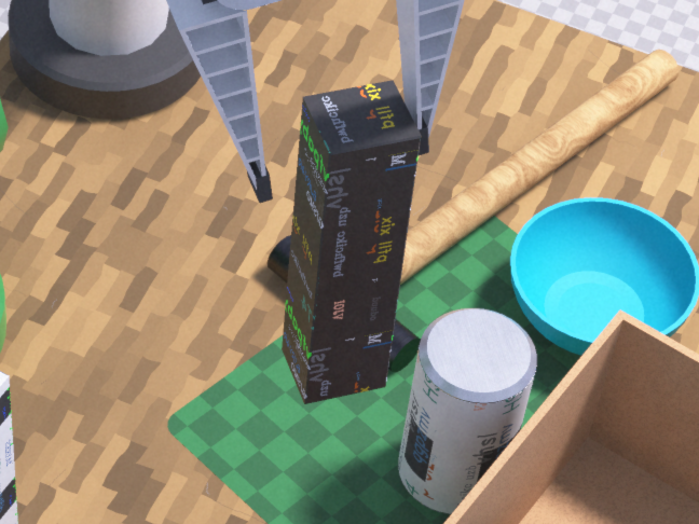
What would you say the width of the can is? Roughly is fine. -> 6 cm
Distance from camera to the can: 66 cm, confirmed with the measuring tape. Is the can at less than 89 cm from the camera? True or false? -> true
